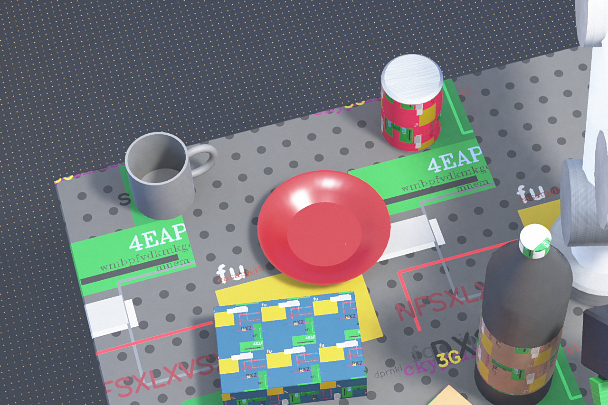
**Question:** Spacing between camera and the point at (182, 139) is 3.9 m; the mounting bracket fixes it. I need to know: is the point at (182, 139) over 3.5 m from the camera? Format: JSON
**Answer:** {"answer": true}

